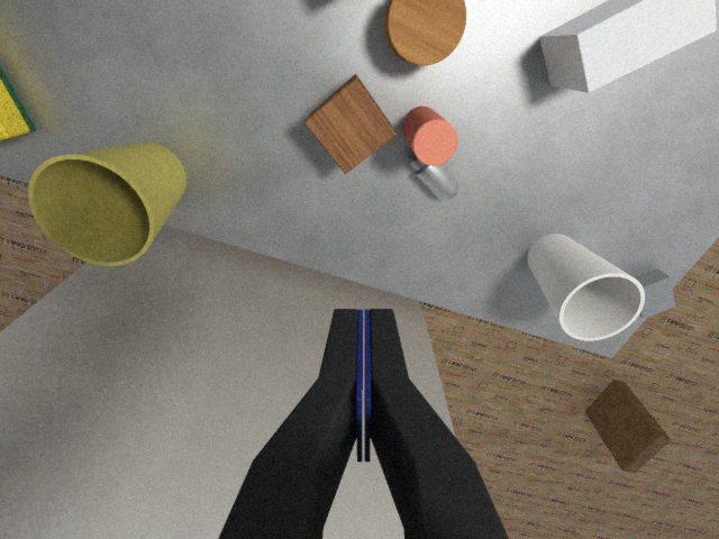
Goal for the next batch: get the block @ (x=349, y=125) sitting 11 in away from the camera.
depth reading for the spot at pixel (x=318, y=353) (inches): 33
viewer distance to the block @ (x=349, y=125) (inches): 11.4
